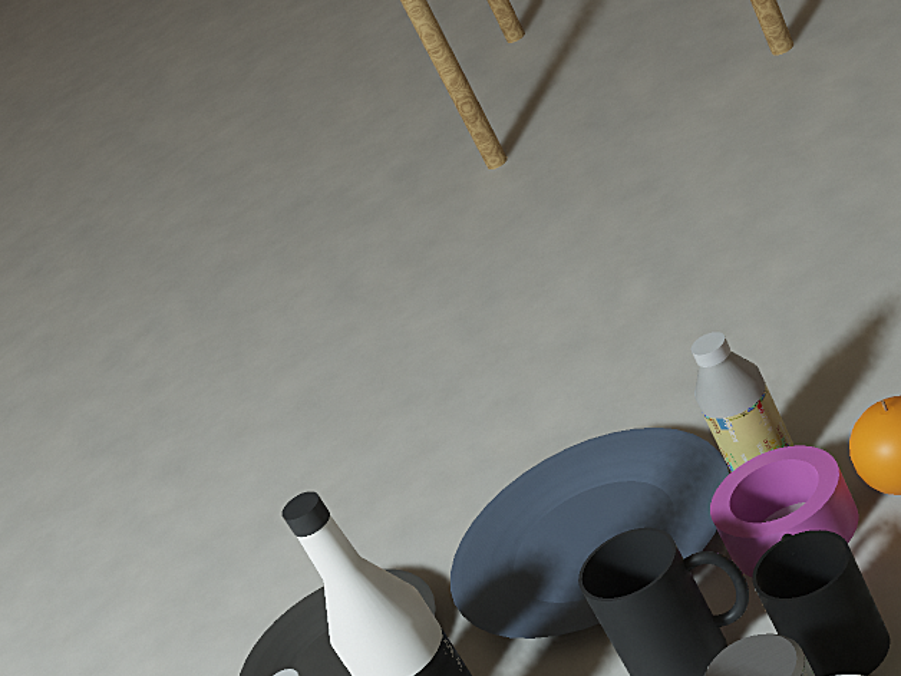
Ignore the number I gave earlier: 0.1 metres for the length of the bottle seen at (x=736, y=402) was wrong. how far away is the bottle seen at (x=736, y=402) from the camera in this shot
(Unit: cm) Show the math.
Actual size ≈ 11.2 cm
Endpoints: (704, 335), (759, 453)
Size in the image = √((759 - 704)² + (453 - 335)²) = 130 px
Focal length ≈ 1850 px
Depth = focal length × actual size / size in the image = 1850 × 11.2 / 130 = 159.4 cm
